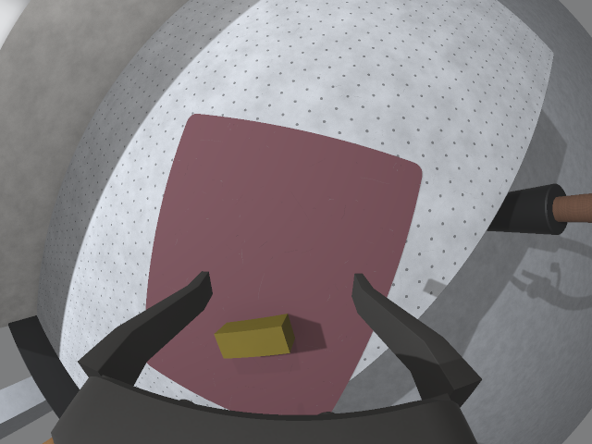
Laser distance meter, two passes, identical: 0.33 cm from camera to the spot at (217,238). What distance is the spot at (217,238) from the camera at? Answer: I think there's been a mix-up: it looks like 0.327 metres, not 0.33 cm.
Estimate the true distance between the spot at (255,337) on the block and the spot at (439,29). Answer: About 0.597 metres apart.
